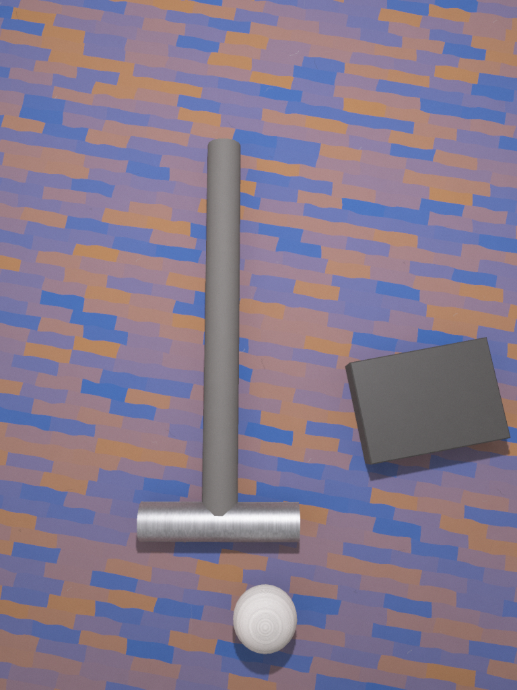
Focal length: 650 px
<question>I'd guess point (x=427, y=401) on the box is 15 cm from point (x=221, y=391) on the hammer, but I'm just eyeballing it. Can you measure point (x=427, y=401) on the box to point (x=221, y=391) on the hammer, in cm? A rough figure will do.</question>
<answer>14 cm</answer>
